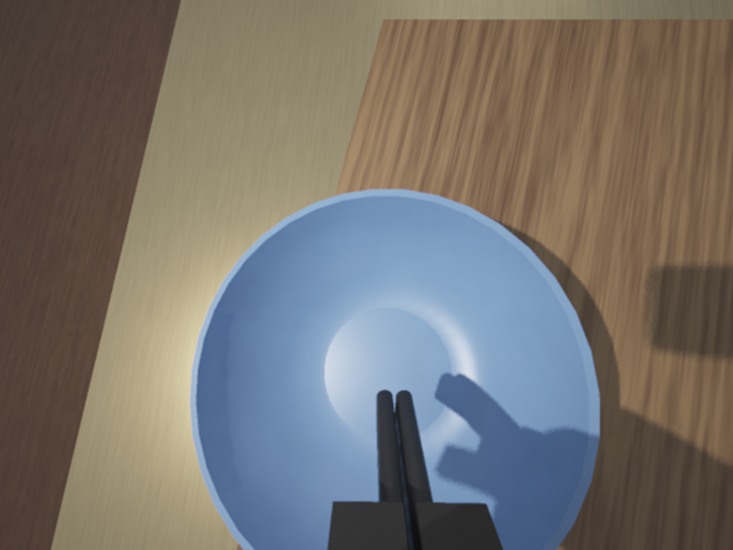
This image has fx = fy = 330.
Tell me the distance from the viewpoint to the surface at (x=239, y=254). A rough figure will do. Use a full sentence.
The distance from the camera to the surface at (x=239, y=254) is 20 centimeters.
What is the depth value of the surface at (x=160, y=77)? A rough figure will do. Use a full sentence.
Relative to the camera, the surface at (x=160, y=77) sits at a depth of 132 centimeters.
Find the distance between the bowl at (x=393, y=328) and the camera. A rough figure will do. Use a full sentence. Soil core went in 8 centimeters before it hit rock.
Along the camera's viewing axis, the bowl at (x=393, y=328) is 17 centimeters out.
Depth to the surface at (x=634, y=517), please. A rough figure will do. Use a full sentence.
The camera is separated from the surface at (x=634, y=517) by 14 centimeters.
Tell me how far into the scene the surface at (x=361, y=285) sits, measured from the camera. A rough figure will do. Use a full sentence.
Measured from the camera, the surface at (x=361, y=285) is 17 centimeters away.
